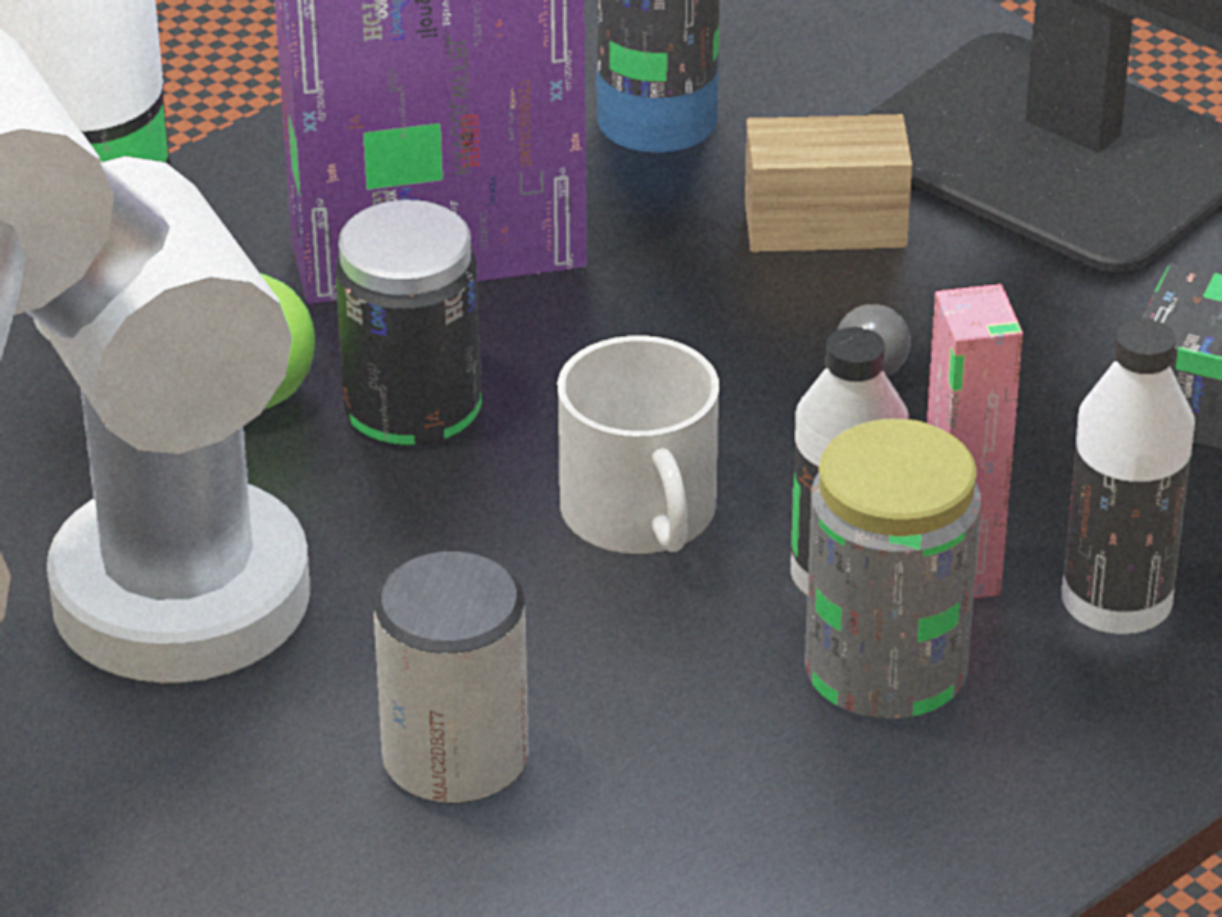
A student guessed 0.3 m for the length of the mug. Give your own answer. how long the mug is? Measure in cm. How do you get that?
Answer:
Distance ~ 202.4 cm
Edge pixels: (638, 336), (638, 552)
Apparent span = 552 - 336 = 216 px
Focal length ~ 3730 px
True span = distance * apparent span / focal length = 202.4 * 216 / 3730 = 11.7 cm
